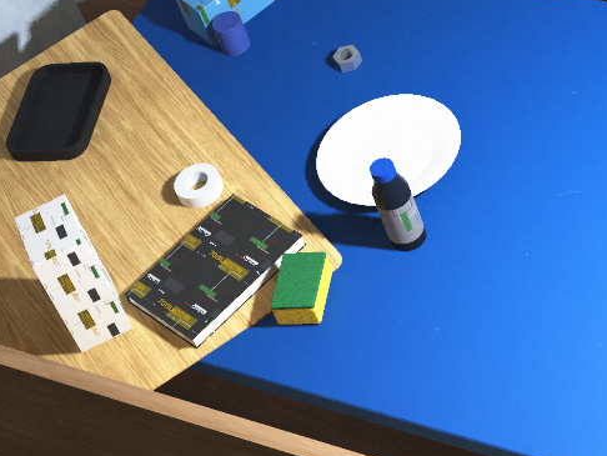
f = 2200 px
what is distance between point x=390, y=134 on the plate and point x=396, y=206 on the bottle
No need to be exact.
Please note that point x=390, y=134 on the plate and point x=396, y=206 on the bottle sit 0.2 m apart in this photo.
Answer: 0.2 m
